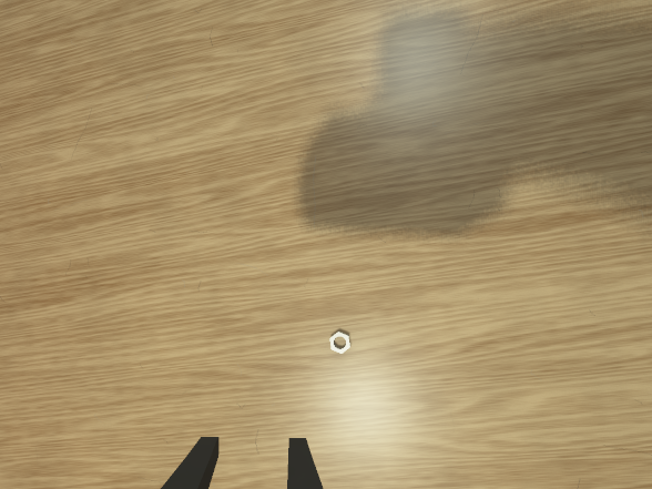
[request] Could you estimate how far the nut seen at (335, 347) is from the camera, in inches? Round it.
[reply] I'd estimate 14 inches.
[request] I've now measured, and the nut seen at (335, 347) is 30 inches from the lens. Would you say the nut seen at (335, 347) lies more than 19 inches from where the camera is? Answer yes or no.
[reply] Yes
